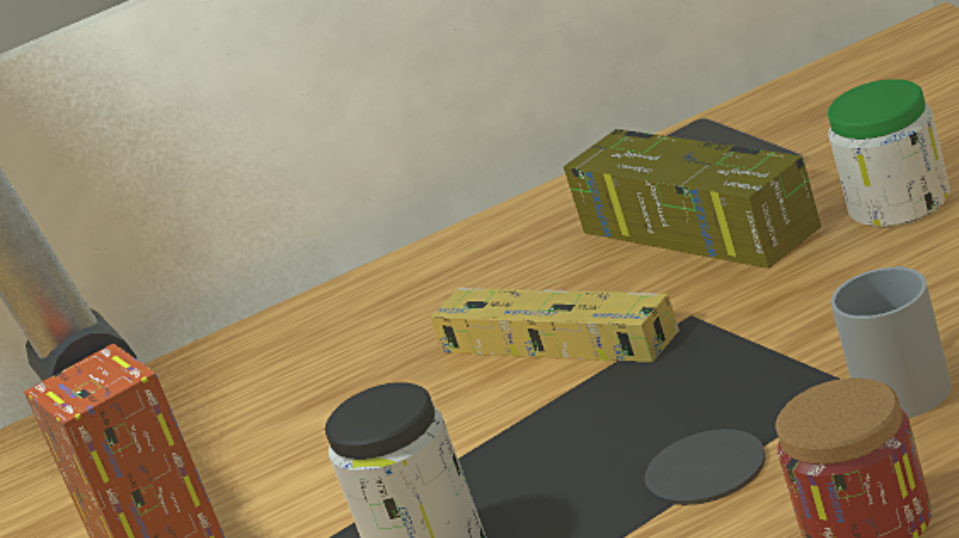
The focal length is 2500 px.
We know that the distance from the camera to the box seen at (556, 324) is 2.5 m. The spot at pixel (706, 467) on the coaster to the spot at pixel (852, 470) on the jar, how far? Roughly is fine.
Around 0.3 m
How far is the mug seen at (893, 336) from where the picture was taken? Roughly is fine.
Around 2.2 m
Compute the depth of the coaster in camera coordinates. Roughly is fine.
Around 2.3 m
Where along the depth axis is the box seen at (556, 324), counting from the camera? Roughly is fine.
2.5 m
